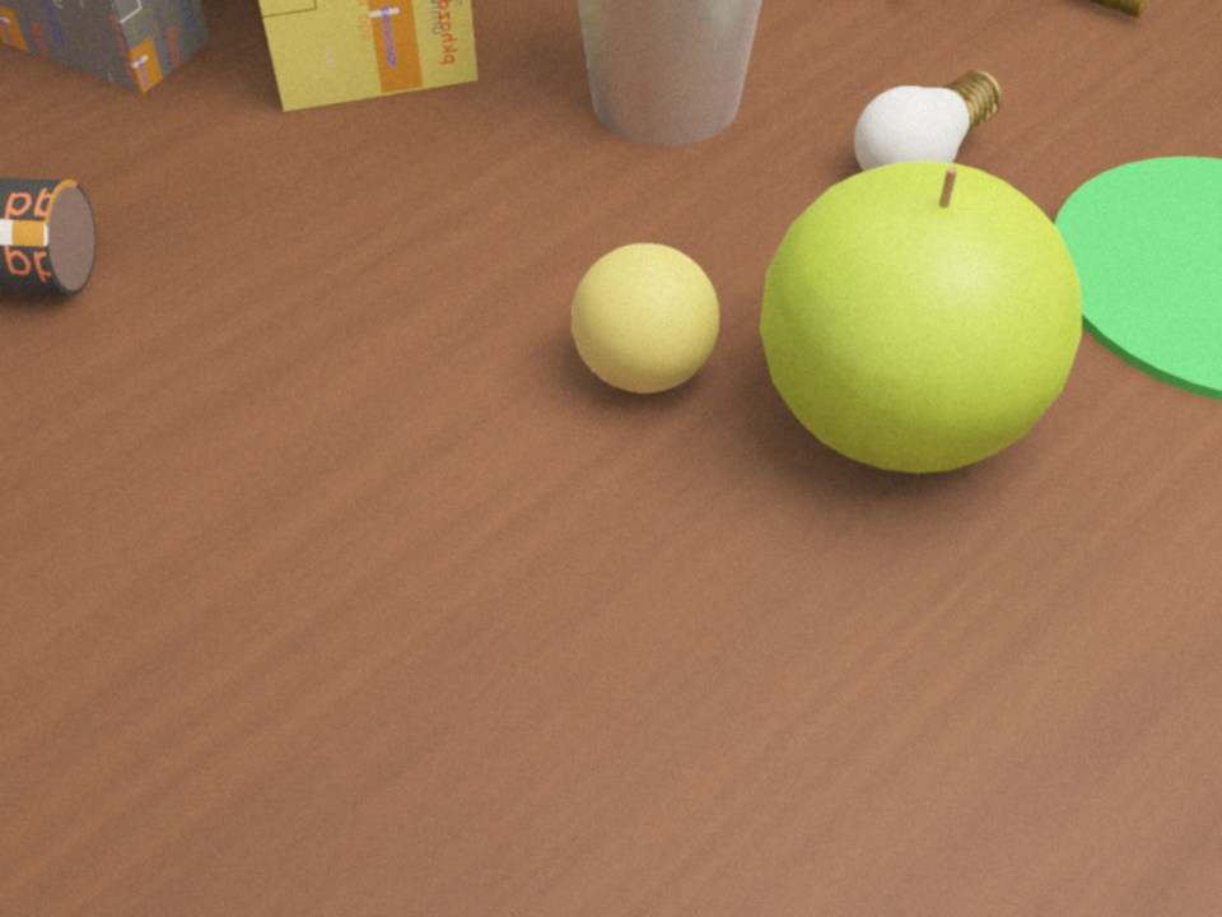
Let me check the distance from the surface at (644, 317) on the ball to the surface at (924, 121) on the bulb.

123 millimetres.

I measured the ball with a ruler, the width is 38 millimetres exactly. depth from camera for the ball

341 millimetres.

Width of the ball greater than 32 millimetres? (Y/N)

Y.

